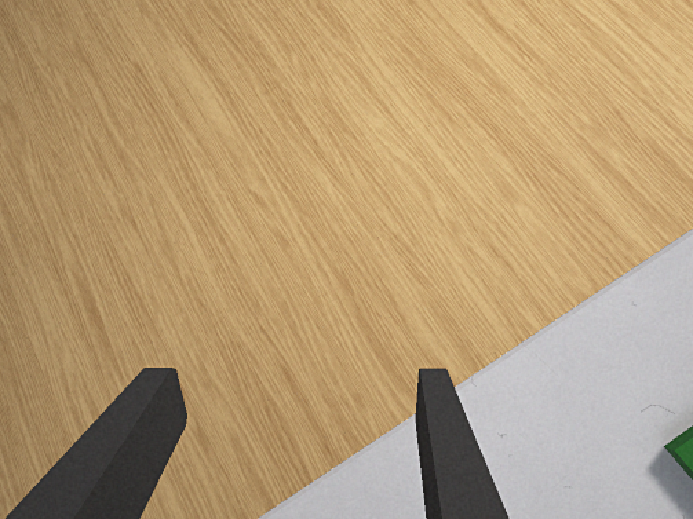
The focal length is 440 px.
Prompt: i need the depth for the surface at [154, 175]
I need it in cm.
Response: I'd estimate 119.5 centimeters.

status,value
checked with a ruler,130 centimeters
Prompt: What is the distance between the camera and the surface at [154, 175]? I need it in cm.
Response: I'll go with the given 130 centimeters.

